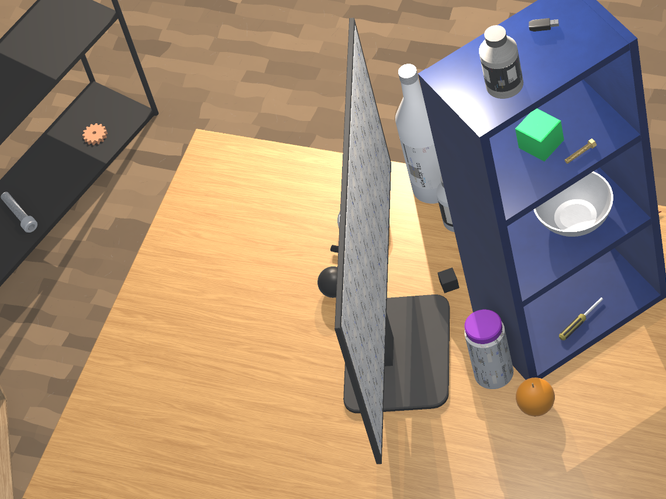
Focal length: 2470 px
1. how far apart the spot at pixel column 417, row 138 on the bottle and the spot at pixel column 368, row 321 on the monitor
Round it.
The distance is about 0.5 m.
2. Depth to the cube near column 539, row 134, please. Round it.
Somewhere near 3.6 m.
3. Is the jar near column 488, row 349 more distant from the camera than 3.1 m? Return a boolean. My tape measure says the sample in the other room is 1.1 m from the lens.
true
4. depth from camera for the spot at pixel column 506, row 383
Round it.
3.9 m.
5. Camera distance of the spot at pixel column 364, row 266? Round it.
Somewhere near 3.7 m.
